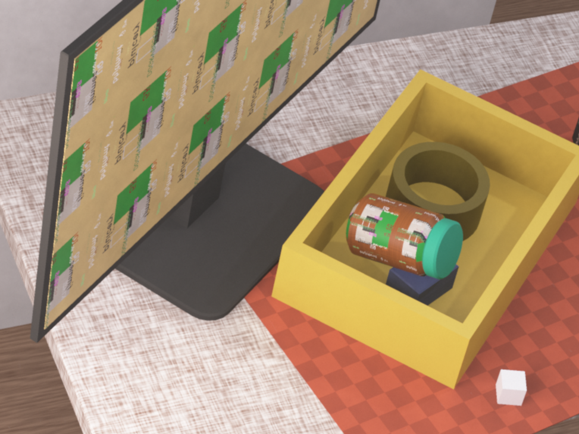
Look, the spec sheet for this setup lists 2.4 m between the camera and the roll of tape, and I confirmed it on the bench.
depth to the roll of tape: 2.4 m
